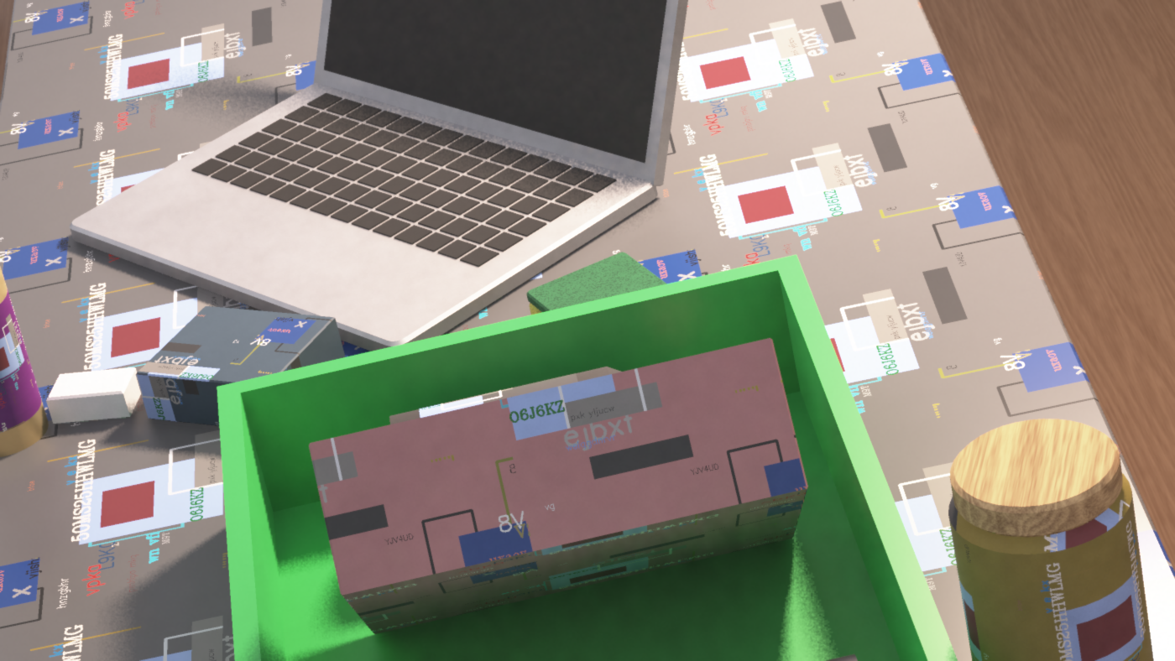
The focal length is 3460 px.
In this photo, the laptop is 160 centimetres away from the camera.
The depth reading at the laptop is 160 centimetres.
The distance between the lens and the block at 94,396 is 146 centimetres.
